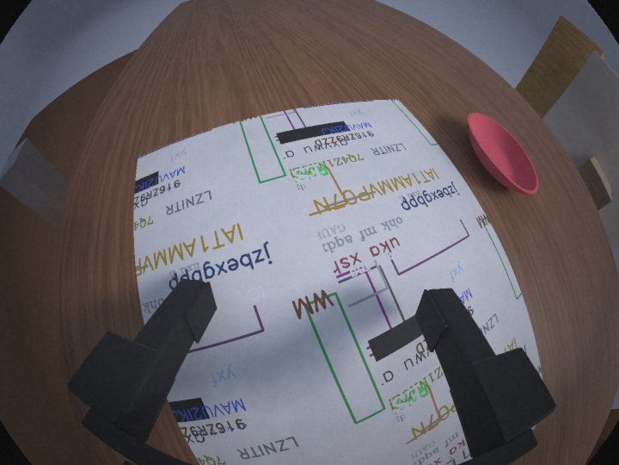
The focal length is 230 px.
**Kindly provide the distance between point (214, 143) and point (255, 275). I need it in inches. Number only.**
3.4

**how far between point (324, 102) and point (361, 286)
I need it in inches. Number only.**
5.2

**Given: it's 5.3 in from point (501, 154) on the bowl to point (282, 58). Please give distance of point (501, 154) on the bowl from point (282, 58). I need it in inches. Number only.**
5.3

